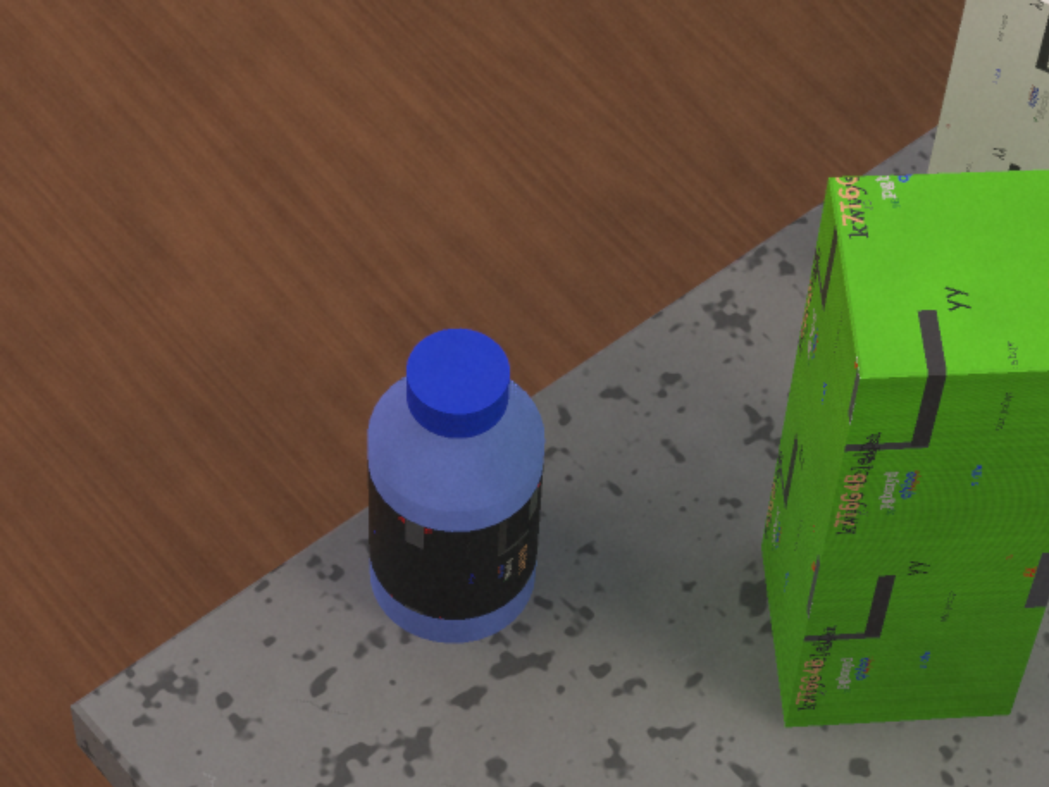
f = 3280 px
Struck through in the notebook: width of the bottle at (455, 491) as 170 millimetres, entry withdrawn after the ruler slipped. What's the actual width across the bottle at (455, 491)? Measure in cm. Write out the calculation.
Distance: about 98.1 cm
Opposite edges: (369, 486), (541, 486)
Span in pixels = 541 - 369 = 172 px
Real span = distance * span in pixels / focal length = 98.1 * 172 / 3280 = 5.1 cm
